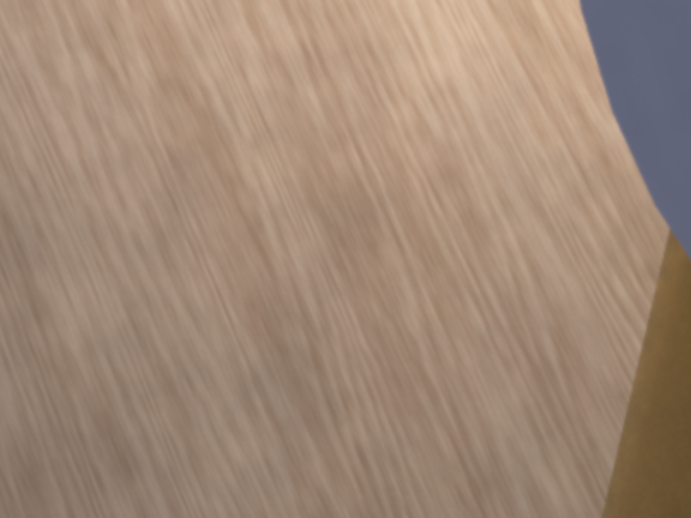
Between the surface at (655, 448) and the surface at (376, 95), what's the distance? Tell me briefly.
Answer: The Euclidean distance from the surface at (655, 448) to the surface at (376, 95) measures 601mm.
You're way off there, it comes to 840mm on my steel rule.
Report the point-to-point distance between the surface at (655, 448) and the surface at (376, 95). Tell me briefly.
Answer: Going straight from the surface at (655, 448) to the surface at (376, 95) covers 840mm.
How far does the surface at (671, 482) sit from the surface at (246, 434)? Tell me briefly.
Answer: From the surface at (246, 434) to the surface at (671, 482) it is 761mm.
